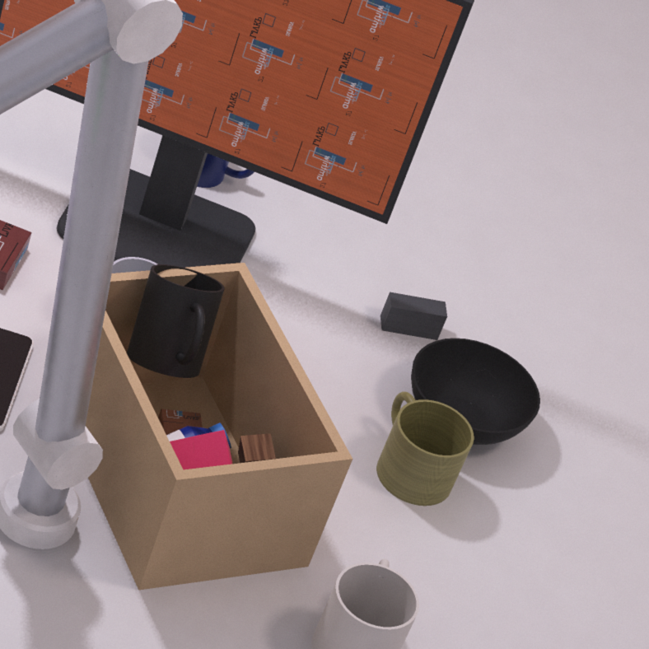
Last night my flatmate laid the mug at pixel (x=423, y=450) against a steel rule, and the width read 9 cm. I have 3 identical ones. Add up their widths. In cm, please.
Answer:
27
